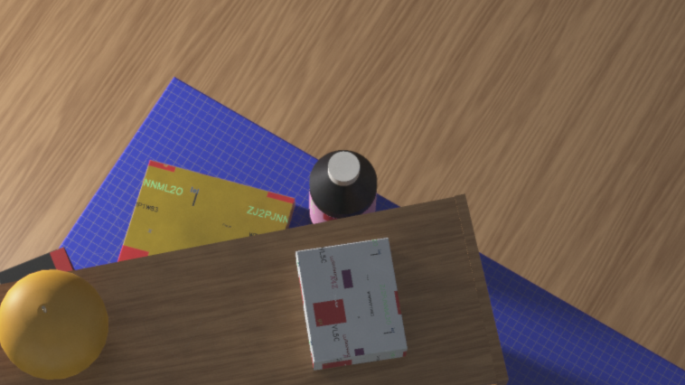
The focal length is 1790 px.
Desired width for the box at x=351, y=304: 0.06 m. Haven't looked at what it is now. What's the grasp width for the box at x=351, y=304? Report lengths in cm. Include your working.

Depth ≈ 138.5 cm
Endpoints: (305, 311), (398, 296)
Apparent size = sqrt((398 - 305)^2 + (311 - 296)^2) = 94 px
Real size = depth * apparent size / focal length = 138.5 * 94 / 1790 = 7.3 cm
